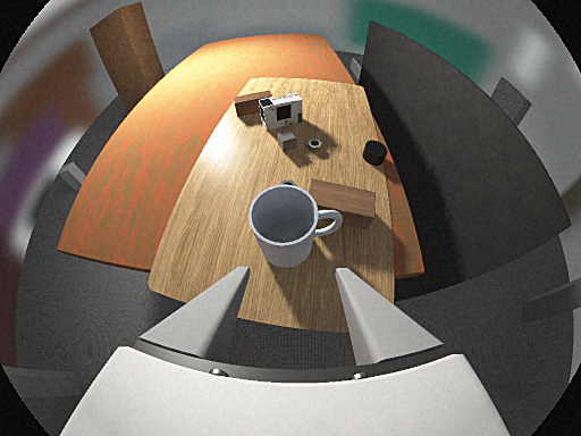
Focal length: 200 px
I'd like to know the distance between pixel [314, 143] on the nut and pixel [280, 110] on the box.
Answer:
Around 10.4 centimeters, point to point.
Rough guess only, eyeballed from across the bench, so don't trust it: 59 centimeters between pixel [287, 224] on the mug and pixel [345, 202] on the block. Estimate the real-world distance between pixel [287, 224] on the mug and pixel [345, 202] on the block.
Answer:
Approximately 9.3 centimeters.
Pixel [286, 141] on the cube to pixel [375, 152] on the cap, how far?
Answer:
That's roughly 17.1 centimeters.
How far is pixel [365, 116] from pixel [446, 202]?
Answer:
43.9 centimeters or so.
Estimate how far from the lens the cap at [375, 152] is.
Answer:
35 centimeters, roughly.
